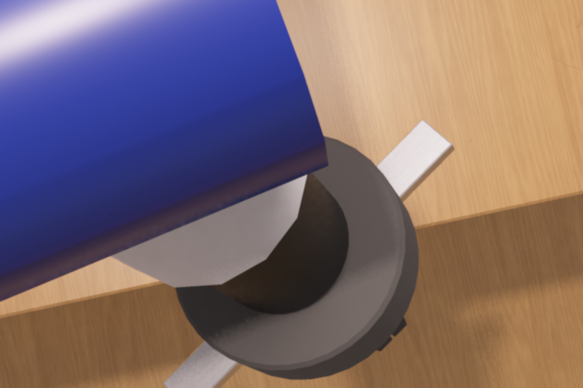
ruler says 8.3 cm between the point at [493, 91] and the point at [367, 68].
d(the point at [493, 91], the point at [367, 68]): 8.3 cm
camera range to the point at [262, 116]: 17.5 cm
